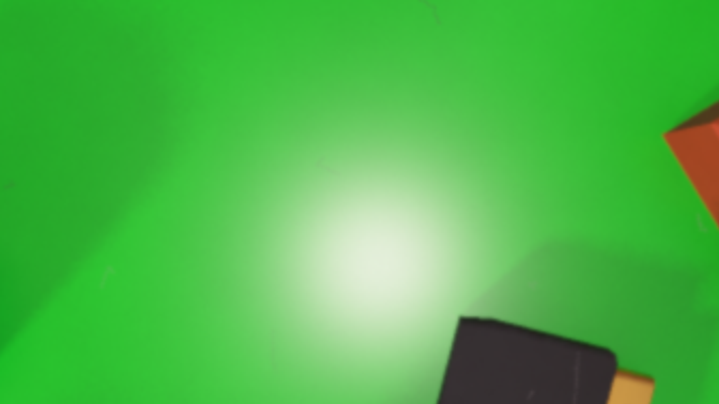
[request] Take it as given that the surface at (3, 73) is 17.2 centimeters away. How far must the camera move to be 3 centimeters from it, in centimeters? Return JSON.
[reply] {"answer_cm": 14.2}
